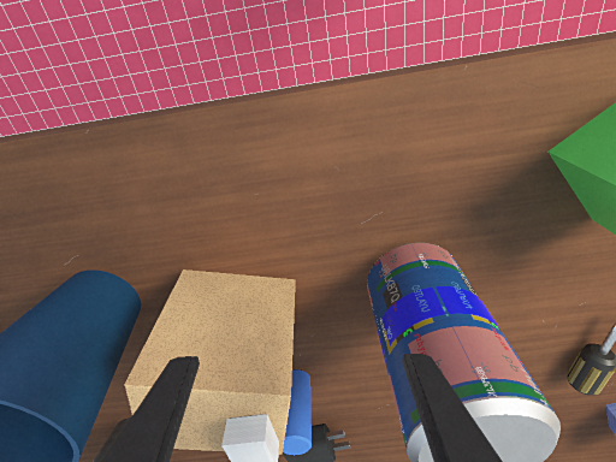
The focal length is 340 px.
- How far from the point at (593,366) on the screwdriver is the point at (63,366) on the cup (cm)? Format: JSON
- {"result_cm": 37.8}
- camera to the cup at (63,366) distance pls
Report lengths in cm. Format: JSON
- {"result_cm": 17.9}
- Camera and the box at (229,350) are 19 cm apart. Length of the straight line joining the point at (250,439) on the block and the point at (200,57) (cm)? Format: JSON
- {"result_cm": 90.8}
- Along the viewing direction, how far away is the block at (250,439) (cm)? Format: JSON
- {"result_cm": 16.6}
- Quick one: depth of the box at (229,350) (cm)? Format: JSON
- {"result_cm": 19}
